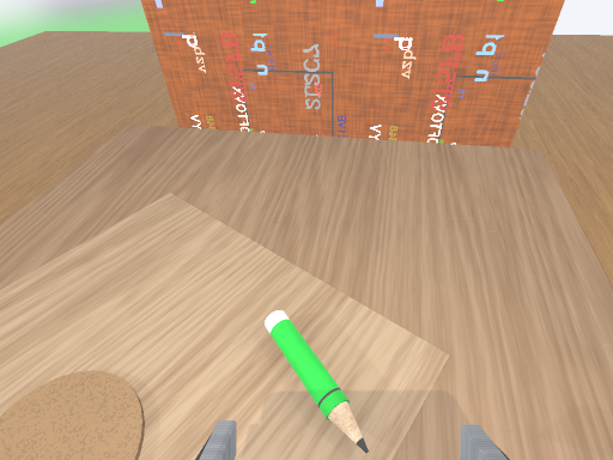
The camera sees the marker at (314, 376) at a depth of 206mm.
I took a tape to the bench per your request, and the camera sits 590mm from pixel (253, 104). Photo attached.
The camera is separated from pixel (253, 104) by 590mm.
